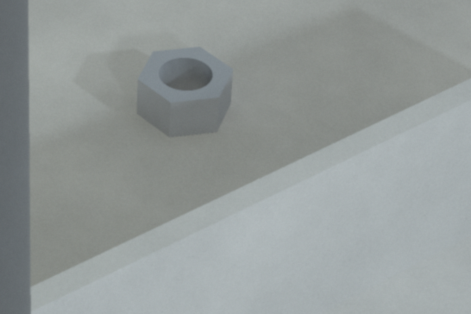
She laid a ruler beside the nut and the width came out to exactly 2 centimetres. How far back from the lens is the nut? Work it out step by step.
Real size = 2.0 cm (from the question)
Edges: (137, 91), (231, 91)
Size in pixels = 231 − 137 = 94 px
Focal length ≈ 2030 px
Depth = focal length × real size / size in pixels = 2030 × 2.0 / 94 = 43.2 cm
